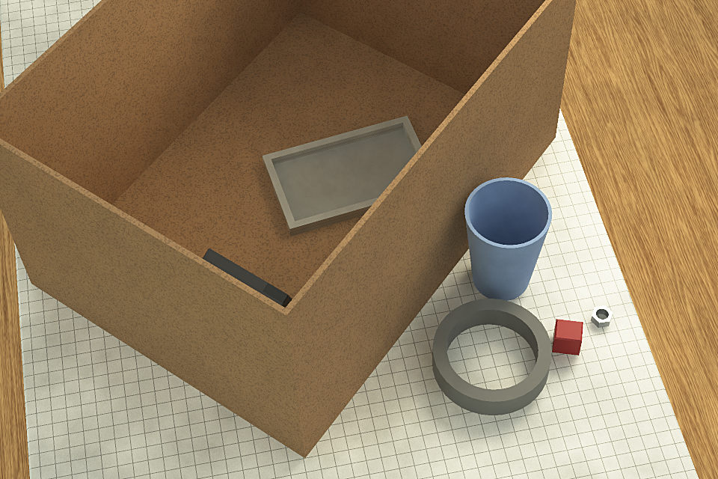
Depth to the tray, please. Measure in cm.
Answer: 124.4 cm
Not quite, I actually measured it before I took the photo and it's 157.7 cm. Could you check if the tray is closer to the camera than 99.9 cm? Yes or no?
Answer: no
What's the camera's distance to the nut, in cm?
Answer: 146.4 cm
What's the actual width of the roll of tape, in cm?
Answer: 12.3 cm
